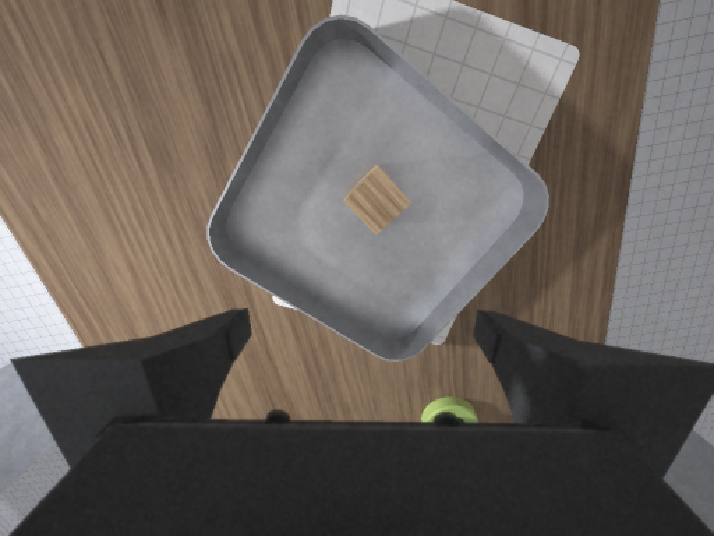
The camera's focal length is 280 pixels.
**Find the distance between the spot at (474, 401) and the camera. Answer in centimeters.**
around 47.1 cm

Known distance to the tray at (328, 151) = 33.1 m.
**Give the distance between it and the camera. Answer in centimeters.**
That 33.1 m doesn't fit this picture. I'd estimate 33.1 cm.

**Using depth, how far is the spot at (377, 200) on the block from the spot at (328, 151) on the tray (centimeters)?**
around 8.9 cm

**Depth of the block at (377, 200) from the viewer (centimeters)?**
around 30.1 cm

